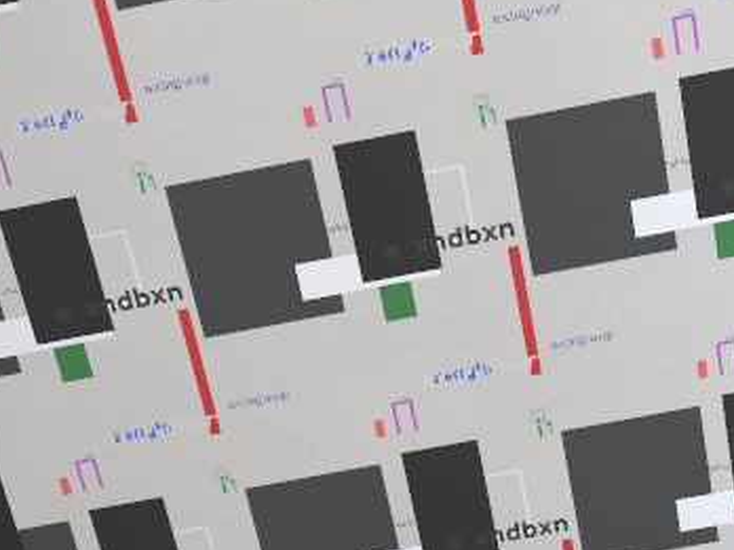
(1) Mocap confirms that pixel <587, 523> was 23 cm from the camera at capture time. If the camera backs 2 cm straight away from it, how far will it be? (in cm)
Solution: 25 cm.
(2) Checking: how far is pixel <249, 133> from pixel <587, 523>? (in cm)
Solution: About 8.6 cm.
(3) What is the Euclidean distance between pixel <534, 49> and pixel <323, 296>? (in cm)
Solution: About 5 cm.
